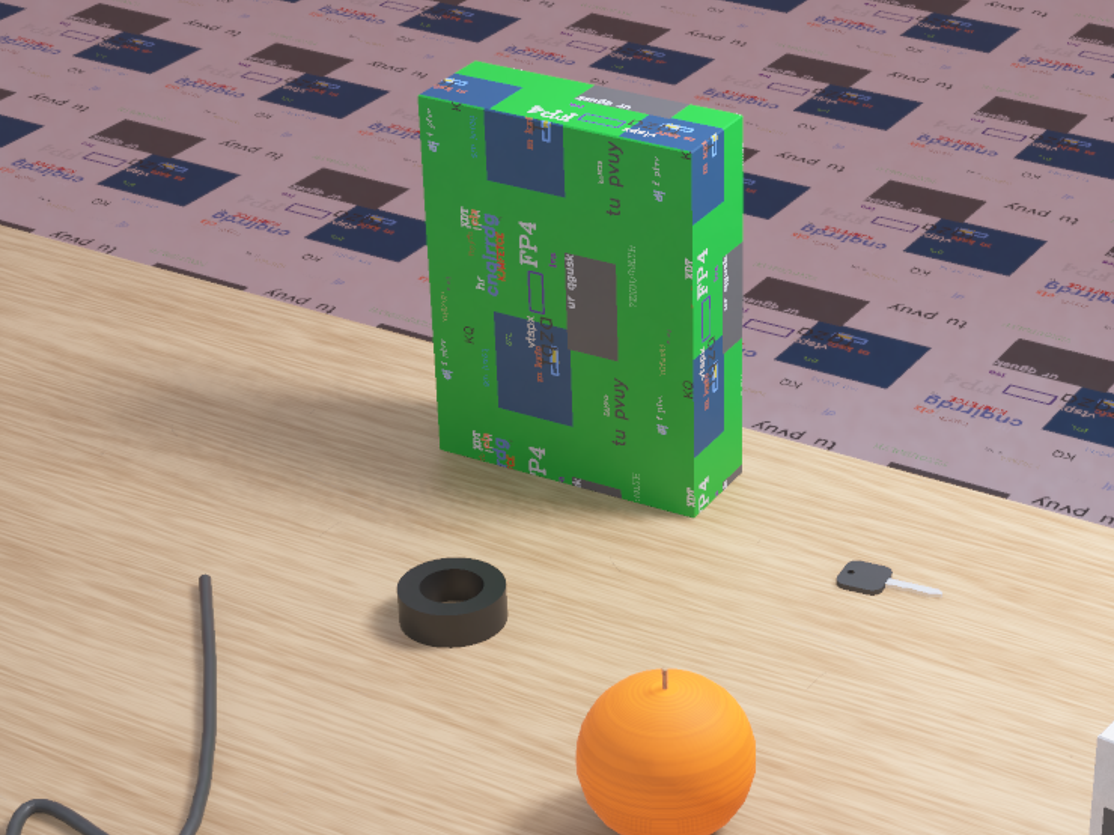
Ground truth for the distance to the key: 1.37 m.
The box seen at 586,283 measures 0.17 m across.
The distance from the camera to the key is 1.37 m.
